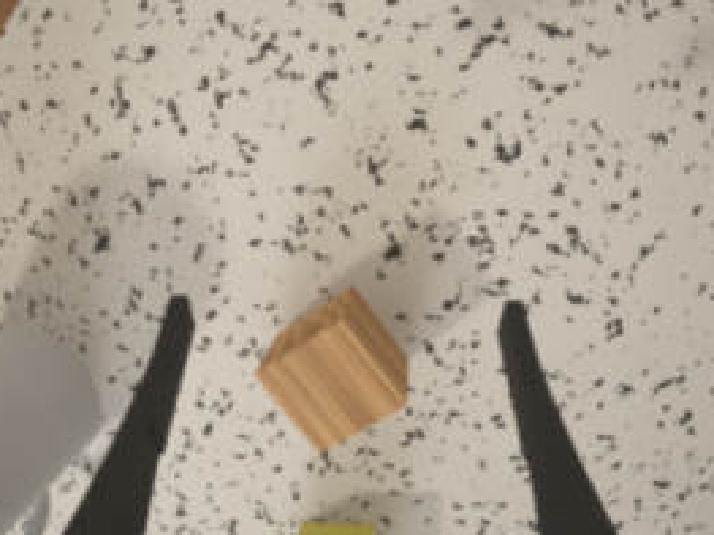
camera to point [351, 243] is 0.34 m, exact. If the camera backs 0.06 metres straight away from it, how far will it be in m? 0.4 metres
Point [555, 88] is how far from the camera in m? 0.305 metres
